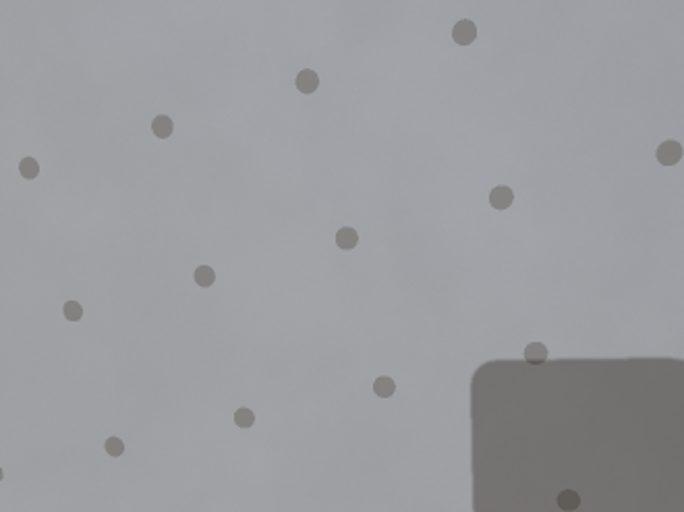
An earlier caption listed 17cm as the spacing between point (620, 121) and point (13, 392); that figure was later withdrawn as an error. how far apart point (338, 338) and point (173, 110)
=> 8.3cm
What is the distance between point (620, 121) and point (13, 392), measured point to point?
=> 20.3cm
